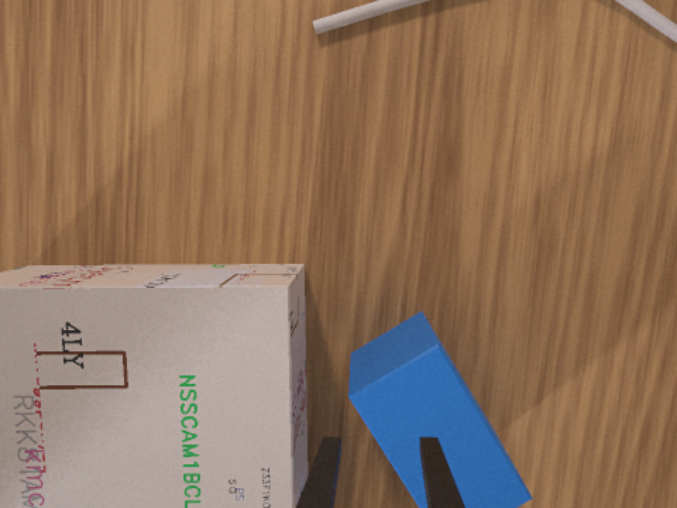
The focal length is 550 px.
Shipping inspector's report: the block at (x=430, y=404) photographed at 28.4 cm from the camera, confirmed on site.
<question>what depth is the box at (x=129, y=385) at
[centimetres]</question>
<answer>The depth is 28.8 cm.</answer>
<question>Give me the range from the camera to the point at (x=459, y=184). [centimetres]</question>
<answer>The depth is 34.7 cm.</answer>
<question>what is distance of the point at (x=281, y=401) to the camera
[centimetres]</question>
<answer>28.6 cm.</answer>
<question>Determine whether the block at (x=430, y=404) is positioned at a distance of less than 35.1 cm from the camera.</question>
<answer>yes</answer>
